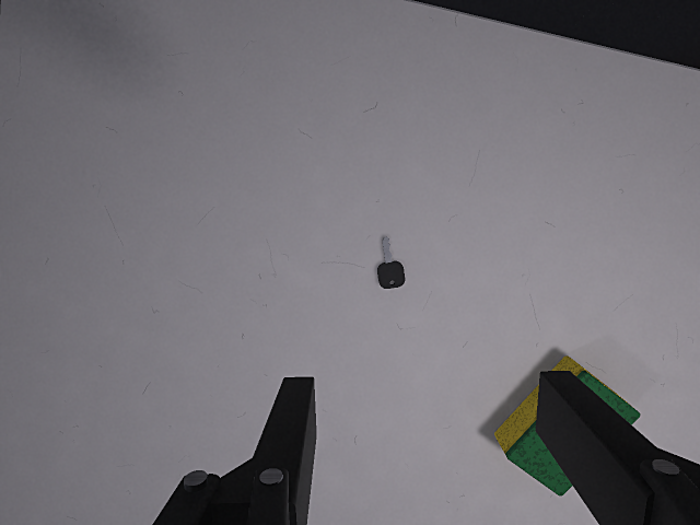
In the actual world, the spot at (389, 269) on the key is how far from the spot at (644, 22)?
approximately 115.4 cm
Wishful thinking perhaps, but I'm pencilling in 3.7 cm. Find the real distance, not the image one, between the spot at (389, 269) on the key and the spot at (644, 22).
approximately 115.4 cm
